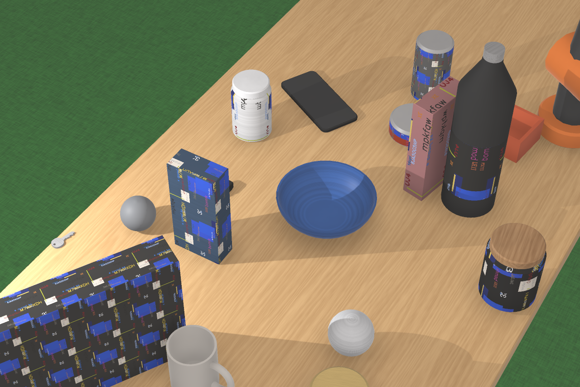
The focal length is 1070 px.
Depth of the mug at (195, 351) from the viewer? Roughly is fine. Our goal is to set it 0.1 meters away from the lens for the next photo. Somewhere near 1.5 meters.
